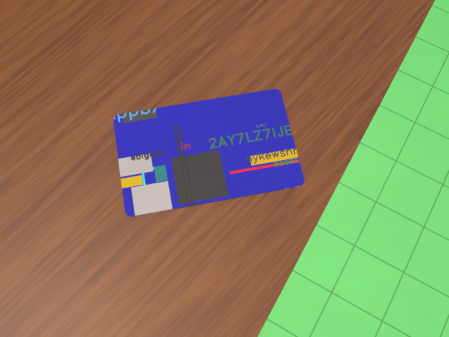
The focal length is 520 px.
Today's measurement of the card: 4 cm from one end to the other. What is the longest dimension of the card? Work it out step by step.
Real size = 4.0 cm (given)
No estimate is needed, so the answer is 4.0 cm.
